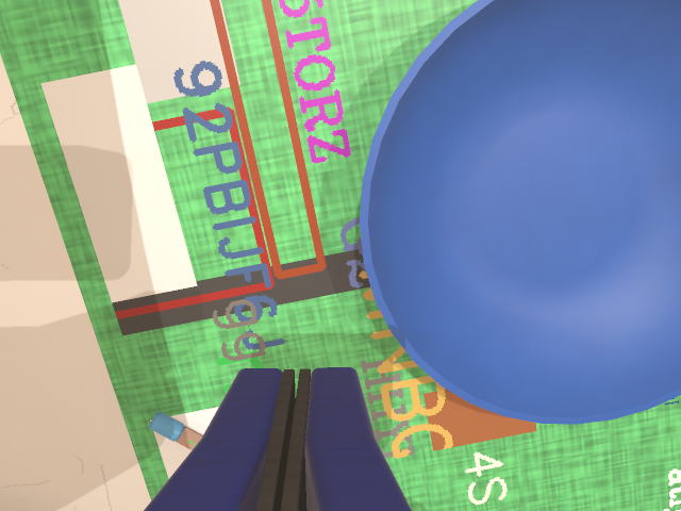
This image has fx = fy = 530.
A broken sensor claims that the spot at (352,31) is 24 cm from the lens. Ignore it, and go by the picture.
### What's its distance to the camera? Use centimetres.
approx. 20 cm

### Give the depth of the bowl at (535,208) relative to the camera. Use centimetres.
approx. 22 cm

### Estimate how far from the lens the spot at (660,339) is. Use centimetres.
approx. 22 cm

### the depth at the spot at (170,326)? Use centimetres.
approx. 23 cm

